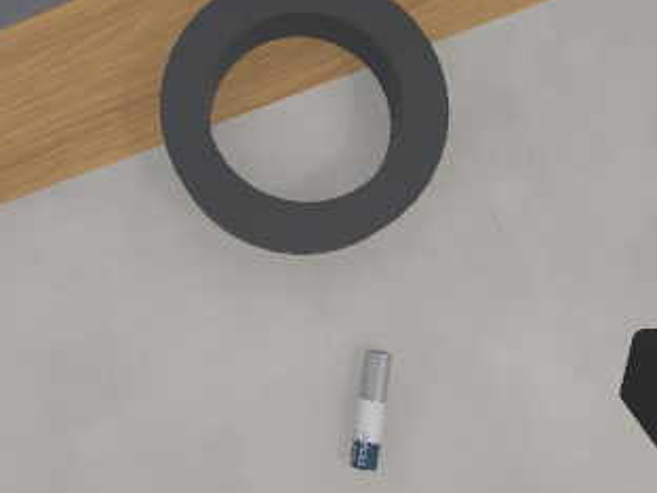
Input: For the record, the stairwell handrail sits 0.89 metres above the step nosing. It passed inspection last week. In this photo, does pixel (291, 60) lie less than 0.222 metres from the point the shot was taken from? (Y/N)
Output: N
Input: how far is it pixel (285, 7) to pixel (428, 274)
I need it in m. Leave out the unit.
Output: 0.122
